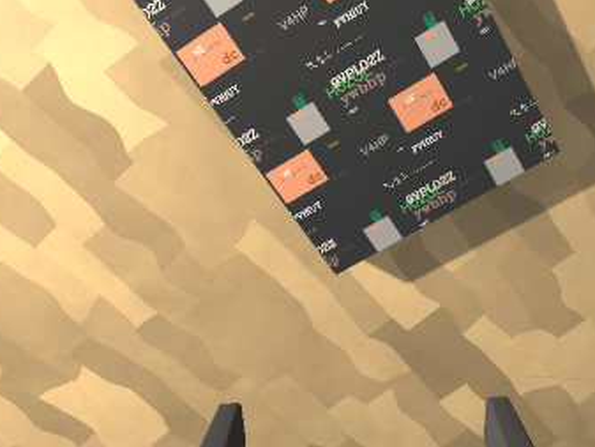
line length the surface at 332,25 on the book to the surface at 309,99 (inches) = 1.5
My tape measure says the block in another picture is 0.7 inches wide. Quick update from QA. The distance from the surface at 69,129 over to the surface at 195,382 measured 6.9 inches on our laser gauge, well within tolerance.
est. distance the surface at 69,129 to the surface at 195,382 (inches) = 6.9
